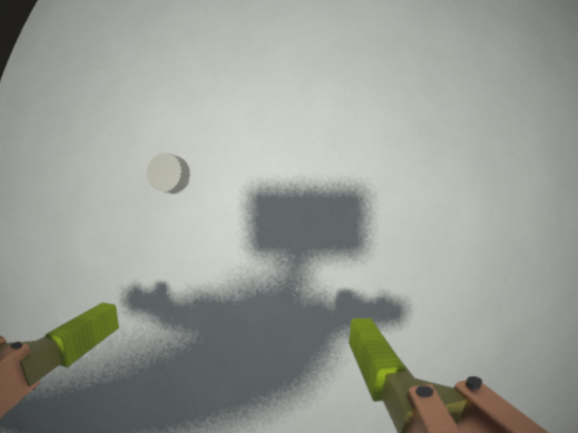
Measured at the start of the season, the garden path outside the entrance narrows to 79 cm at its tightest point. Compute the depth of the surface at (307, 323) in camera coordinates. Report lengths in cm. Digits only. 16.8
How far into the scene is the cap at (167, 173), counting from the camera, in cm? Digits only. 14.9
